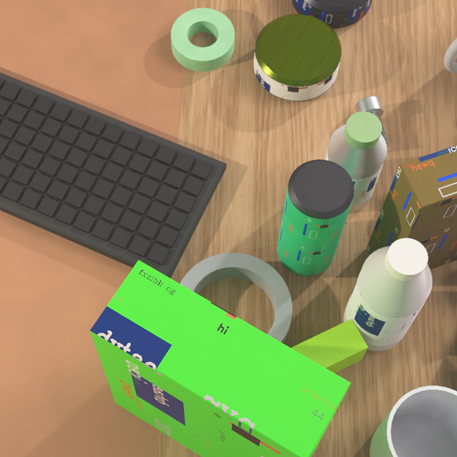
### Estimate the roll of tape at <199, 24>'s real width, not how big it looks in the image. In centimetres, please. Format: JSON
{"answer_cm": 6.3}

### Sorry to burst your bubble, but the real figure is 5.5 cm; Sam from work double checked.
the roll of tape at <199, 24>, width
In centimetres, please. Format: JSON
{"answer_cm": 5.5}

